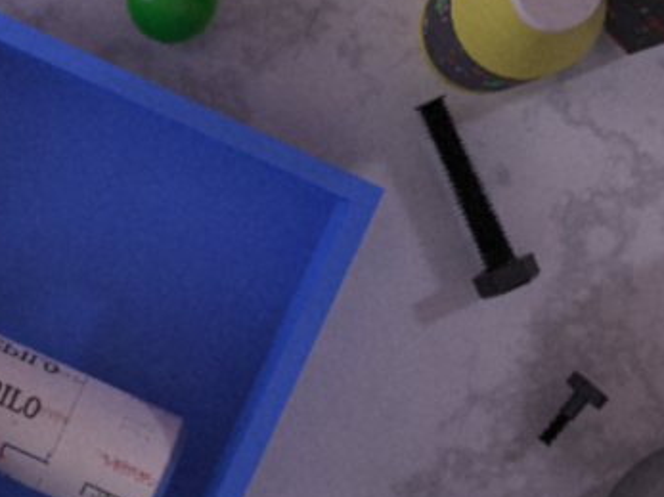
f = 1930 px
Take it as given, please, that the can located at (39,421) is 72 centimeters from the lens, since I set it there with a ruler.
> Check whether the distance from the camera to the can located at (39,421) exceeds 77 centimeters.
No.
